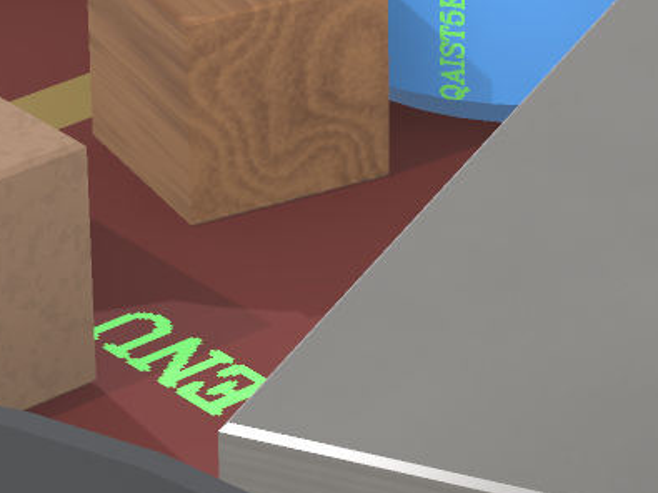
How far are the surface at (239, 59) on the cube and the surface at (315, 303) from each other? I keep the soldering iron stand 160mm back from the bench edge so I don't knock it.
37mm

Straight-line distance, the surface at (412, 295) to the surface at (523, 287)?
13mm

